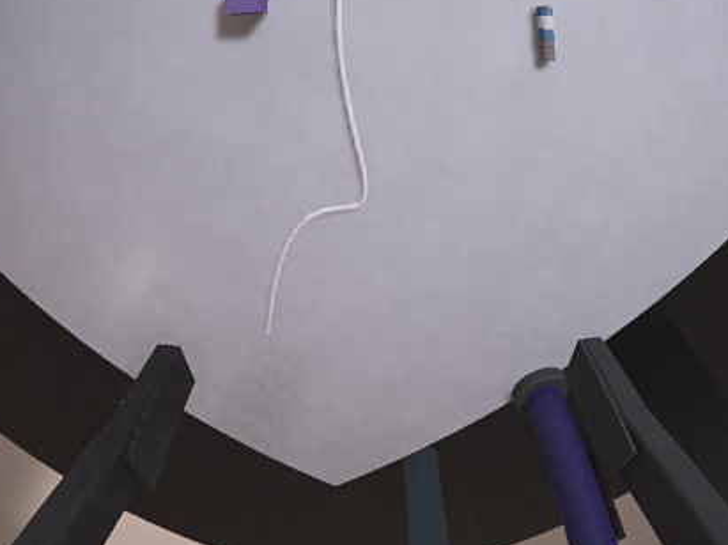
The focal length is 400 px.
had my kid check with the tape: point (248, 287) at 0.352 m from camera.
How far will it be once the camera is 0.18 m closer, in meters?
0.172 m
